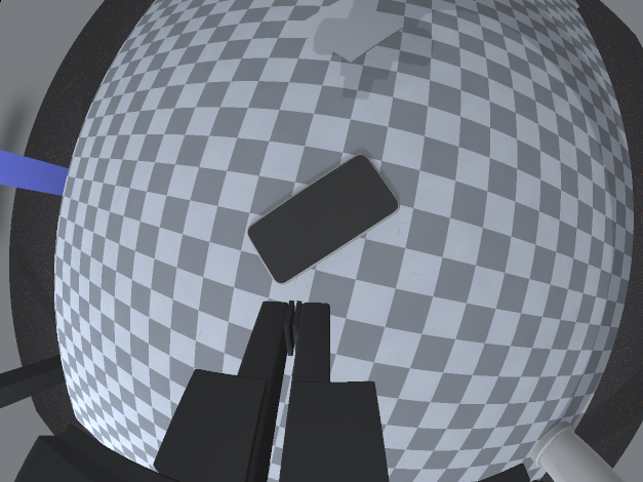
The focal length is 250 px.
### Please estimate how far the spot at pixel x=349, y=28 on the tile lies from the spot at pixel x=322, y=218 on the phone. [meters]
0.264 meters.

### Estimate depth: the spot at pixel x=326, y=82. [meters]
0.252 meters.

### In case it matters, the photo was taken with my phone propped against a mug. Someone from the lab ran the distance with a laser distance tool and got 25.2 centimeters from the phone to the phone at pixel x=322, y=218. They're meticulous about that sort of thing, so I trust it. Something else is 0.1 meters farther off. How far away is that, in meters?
0.352 meters.

